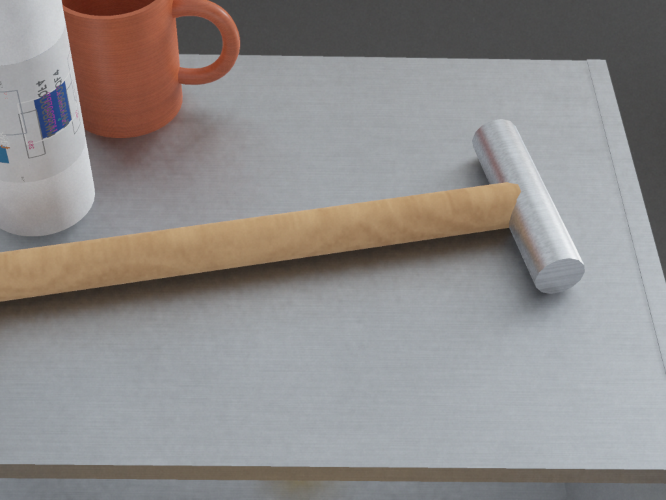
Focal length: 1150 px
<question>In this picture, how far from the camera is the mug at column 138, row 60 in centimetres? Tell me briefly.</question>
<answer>Depth: 64.3 centimetres.</answer>
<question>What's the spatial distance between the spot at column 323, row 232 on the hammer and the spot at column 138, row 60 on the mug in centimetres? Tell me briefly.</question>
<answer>~14.8 centimetres</answer>
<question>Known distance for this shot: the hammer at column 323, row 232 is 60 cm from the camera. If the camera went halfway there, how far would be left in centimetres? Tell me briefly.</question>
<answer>It works out to 30 centimetres.</answer>
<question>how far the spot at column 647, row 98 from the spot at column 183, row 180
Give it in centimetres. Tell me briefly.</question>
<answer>Straight line: 194.7 centimetres.</answer>
